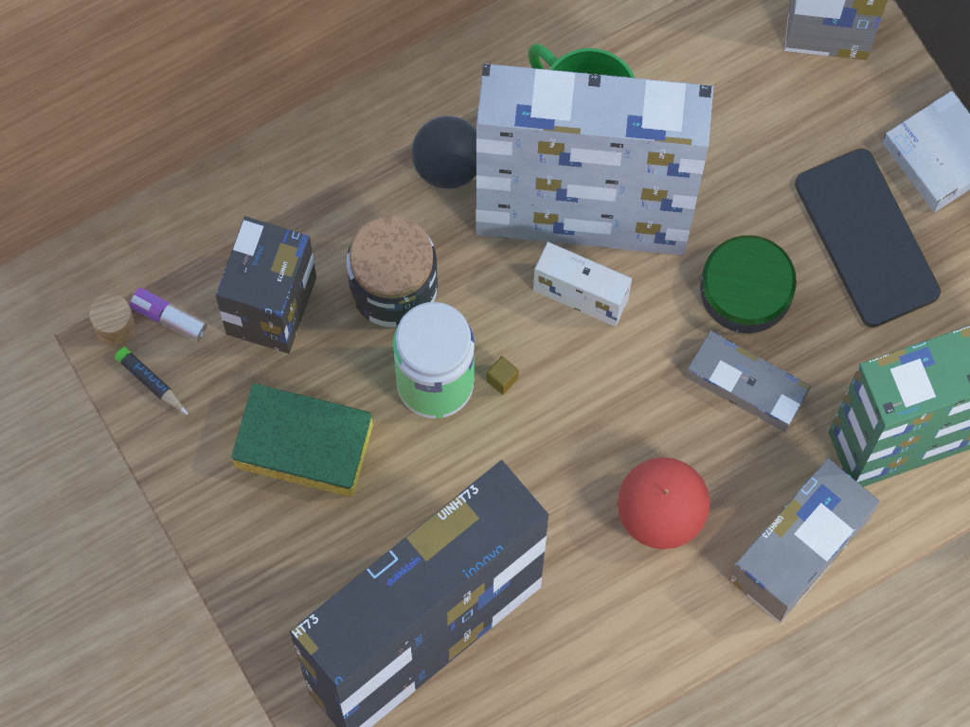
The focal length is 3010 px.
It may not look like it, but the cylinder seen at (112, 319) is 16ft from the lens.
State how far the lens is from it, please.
The camera sees the cylinder seen at (112, 319) at a depth of 16ft.

